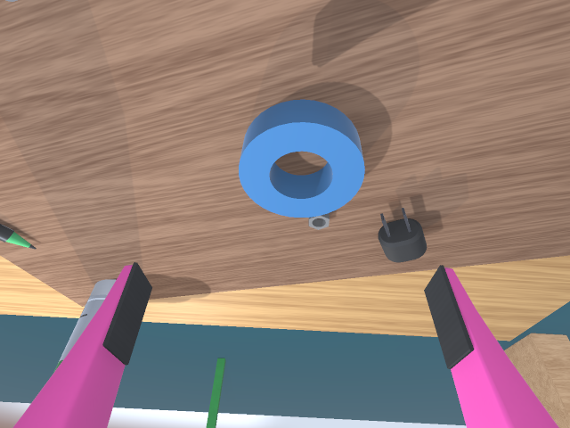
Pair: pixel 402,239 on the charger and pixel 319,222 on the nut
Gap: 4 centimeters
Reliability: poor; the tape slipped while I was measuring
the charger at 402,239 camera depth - 20 centimeters.
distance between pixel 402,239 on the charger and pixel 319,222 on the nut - 5 centimeters.
